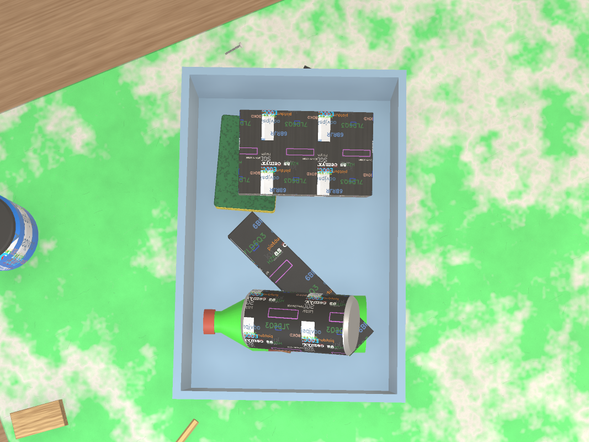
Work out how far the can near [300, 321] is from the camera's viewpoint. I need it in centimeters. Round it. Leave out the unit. 118
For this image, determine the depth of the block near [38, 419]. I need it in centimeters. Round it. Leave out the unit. 131
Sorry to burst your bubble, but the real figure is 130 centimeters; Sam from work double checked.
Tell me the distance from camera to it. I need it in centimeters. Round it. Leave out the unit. 130
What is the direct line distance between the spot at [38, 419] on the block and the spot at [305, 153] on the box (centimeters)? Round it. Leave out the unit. 45
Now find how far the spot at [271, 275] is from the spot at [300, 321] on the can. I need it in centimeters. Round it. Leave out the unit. 8
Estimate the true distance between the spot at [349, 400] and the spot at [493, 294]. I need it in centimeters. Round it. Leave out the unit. 25
